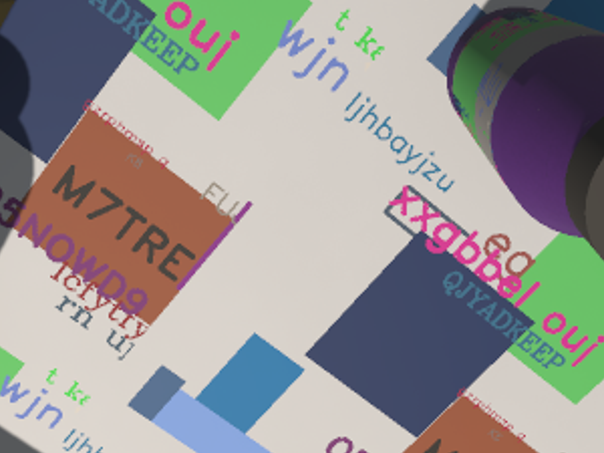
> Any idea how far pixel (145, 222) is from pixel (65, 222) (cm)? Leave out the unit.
2.8
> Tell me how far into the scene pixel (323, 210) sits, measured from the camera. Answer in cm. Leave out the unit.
27.4
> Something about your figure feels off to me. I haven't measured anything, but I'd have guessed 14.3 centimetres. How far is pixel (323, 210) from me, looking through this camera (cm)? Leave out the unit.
27.4
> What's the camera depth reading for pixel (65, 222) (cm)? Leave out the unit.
27.9
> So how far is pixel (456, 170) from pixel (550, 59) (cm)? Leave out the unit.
10.3
